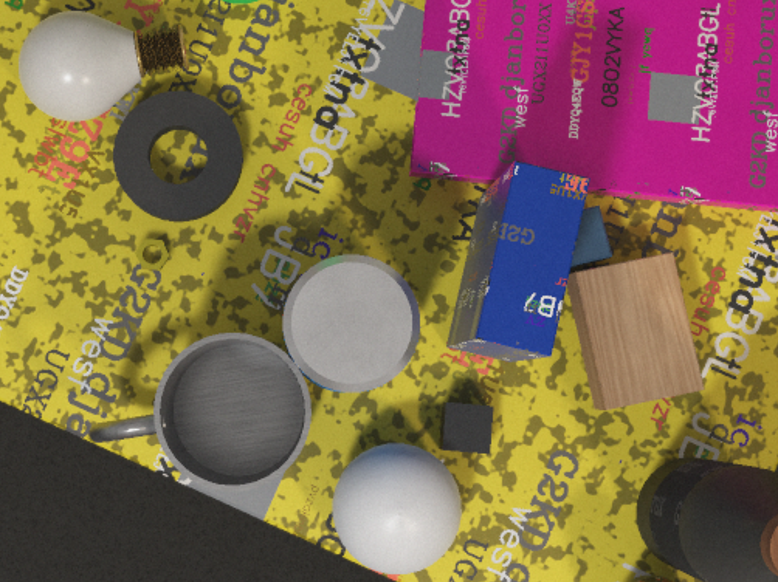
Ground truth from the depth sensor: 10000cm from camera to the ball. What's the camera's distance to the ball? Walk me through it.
10000cm can't be right, so I'll go by the picture.
Real size ≈ 6.4 cm
Endpoints: (333, 508), (461, 508)
Apparent size = 461 - 333 = 128 px
Focal length ≈ 1930 px
Distance = focal length × real size / apparent size = 1930 × 6.4 / 128 = 96.5 cm
